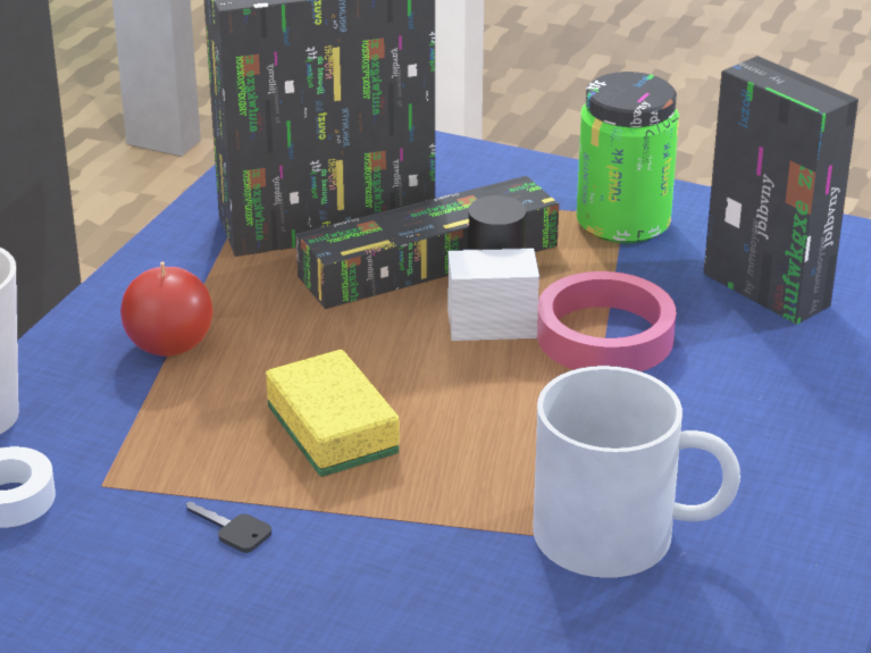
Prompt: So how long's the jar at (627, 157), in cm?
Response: 13 cm

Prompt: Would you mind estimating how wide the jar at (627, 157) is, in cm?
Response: 7.1 cm

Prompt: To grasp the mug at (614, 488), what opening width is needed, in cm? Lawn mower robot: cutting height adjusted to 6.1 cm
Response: 11.9 cm

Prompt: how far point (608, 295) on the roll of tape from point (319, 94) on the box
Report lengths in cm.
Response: 25.7 cm

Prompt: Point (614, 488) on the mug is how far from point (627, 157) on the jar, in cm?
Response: 37.8 cm

